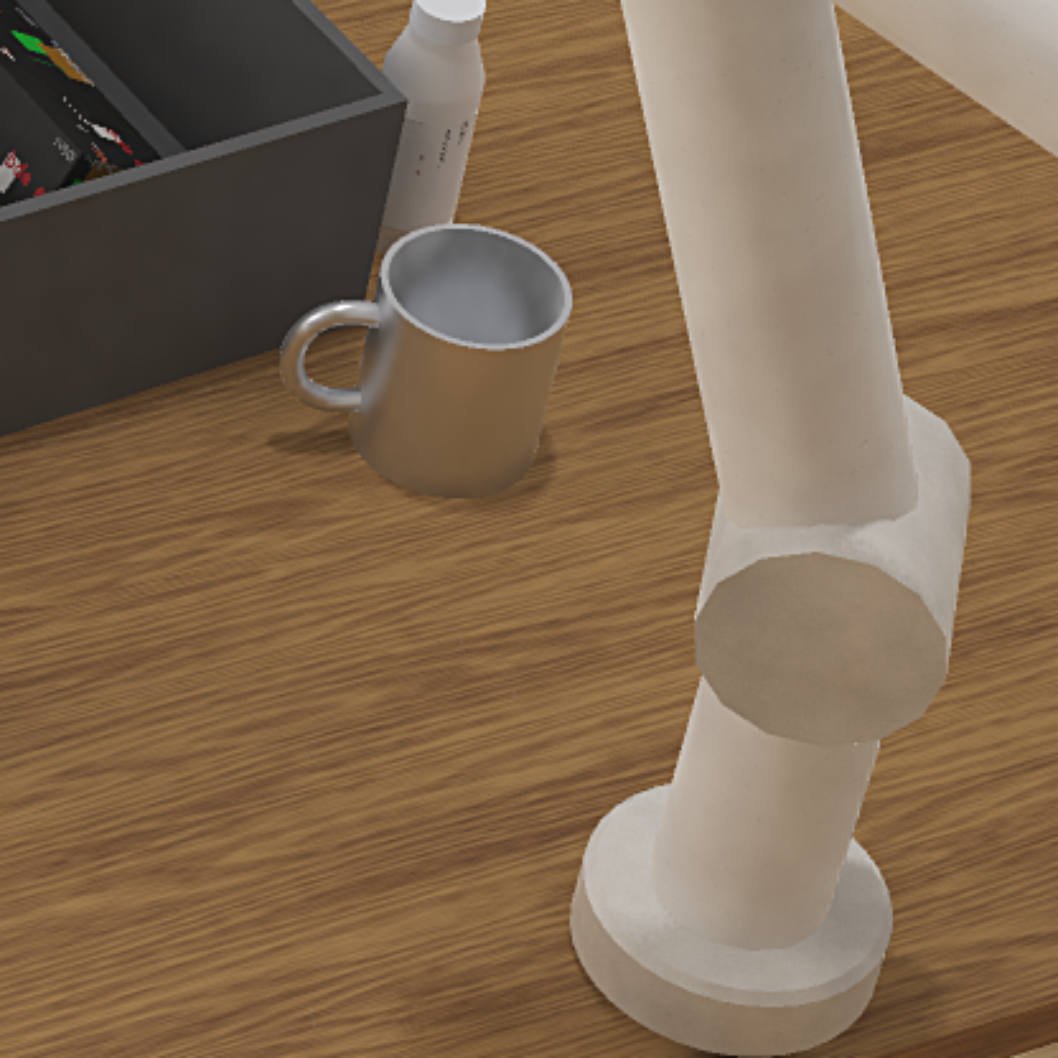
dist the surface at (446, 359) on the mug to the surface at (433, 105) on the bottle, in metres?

0.15 m

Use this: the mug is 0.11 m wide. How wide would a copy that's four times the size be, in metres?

0.44 m

